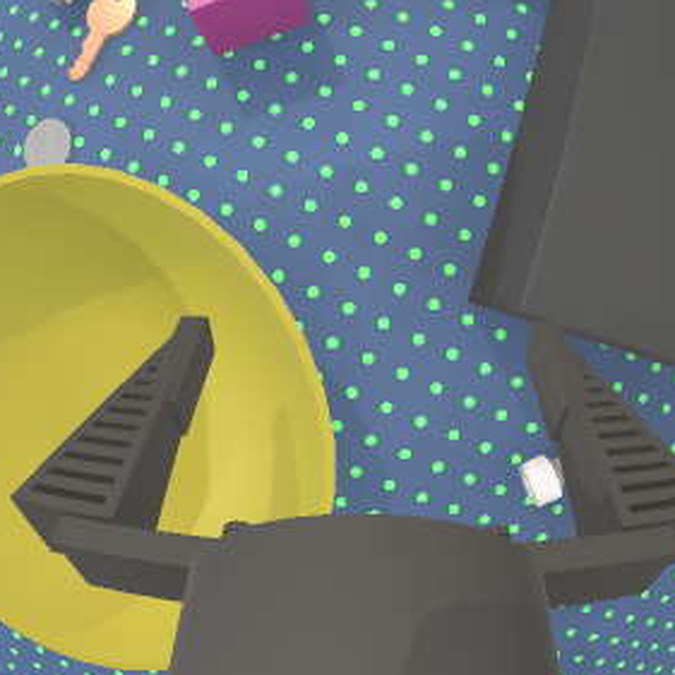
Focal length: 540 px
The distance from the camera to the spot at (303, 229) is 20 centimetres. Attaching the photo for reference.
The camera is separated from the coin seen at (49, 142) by 19.6 centimetres.
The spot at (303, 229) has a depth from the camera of 20 centimetres.
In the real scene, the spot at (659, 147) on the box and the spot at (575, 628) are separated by 21.6 centimetres, point to point.
